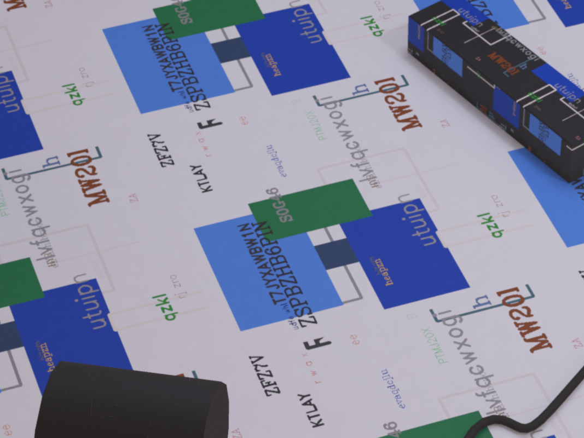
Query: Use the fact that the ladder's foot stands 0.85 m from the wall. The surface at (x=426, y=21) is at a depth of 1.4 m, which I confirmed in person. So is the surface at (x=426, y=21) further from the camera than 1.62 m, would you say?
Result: No.
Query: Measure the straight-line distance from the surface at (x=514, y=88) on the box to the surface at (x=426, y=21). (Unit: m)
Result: 0.08
